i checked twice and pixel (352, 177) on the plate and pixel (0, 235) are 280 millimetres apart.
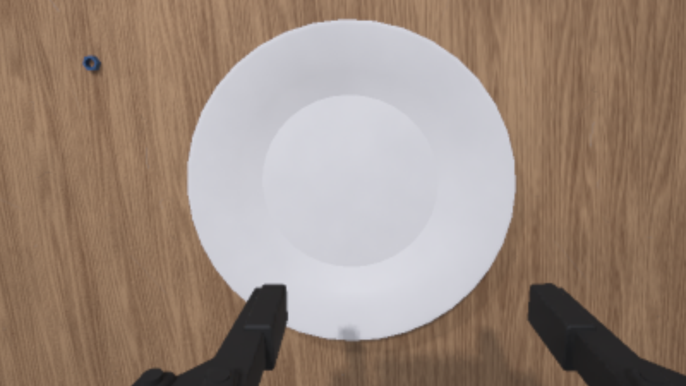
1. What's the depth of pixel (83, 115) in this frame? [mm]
308
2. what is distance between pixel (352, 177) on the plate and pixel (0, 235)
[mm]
280
